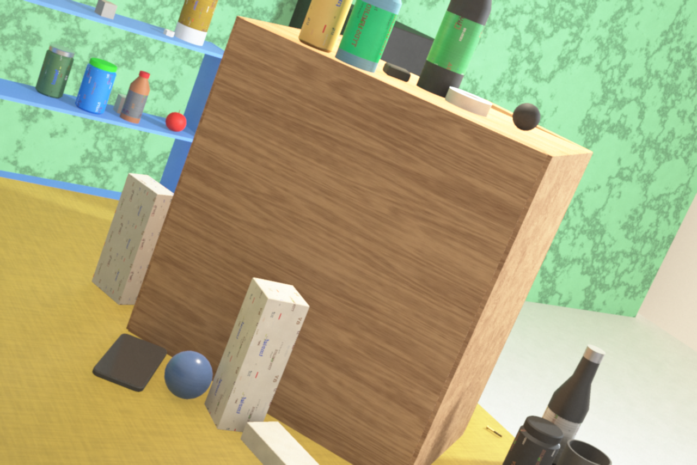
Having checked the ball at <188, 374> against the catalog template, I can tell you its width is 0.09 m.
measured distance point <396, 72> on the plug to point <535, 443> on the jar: 0.82 m.
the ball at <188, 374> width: 0.09 m.
